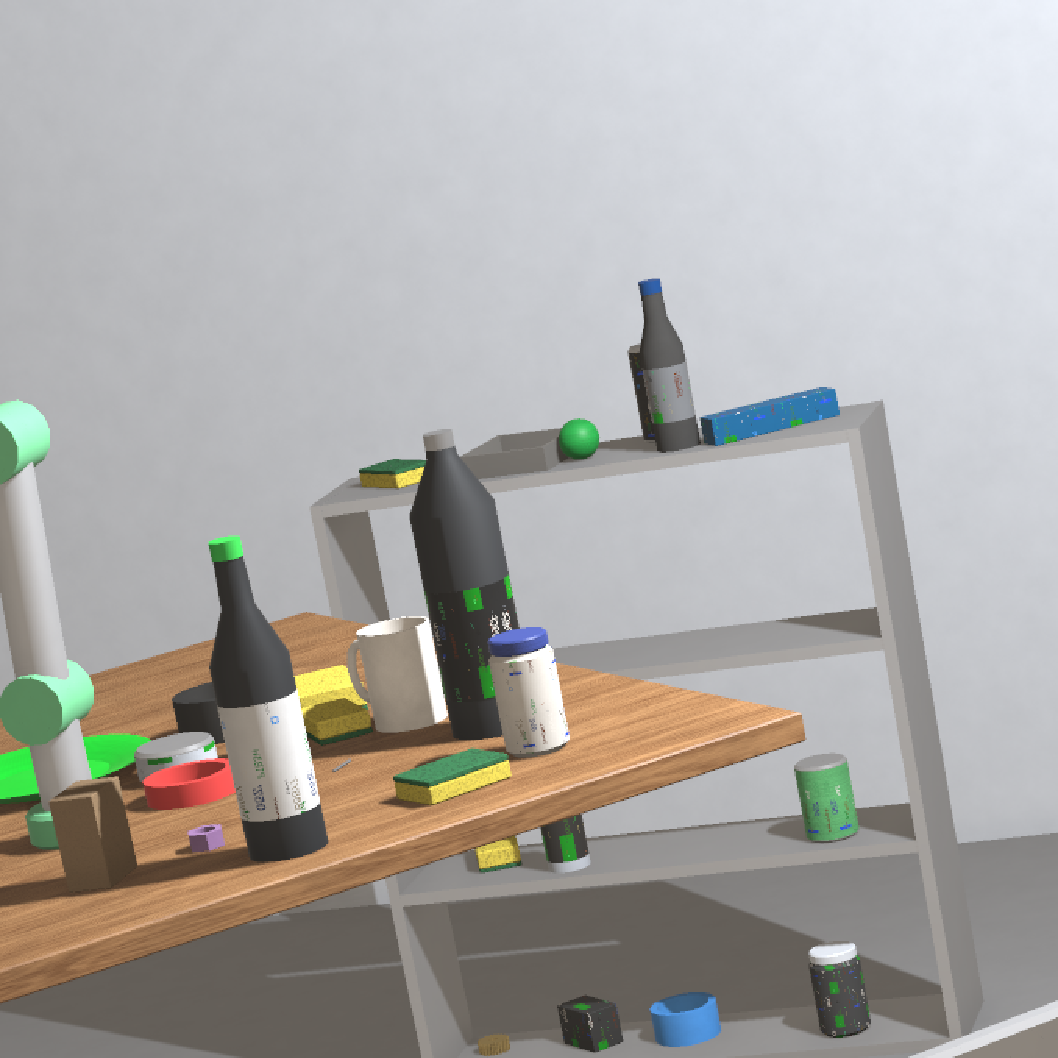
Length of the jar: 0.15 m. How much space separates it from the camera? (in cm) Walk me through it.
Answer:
Real span = 15.0 cm (as stated)
Edge pixels: (515, 629), (539, 755)
Span in the image = √((539 - 515)² + (755 - 629)²) = 128 px
Focal length ≈ 3720 px
Depth = focal length × real span / span in the image = 3720 × 15.0 / 128 = 435.9 cm
